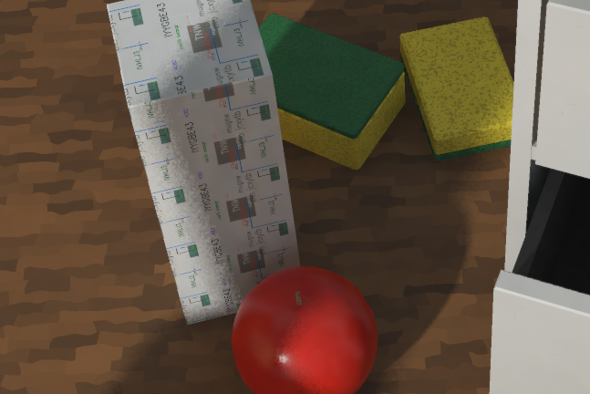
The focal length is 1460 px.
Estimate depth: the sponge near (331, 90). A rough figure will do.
In camera coordinates, the sponge near (331, 90) has a depth of 0.92 m.

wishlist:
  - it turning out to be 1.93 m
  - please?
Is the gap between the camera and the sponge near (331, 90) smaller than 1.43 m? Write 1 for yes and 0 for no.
1

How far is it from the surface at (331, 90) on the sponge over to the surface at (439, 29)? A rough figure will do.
A string stretched from the surface at (331, 90) on the sponge to the surface at (439, 29) would measure 0.09 m.

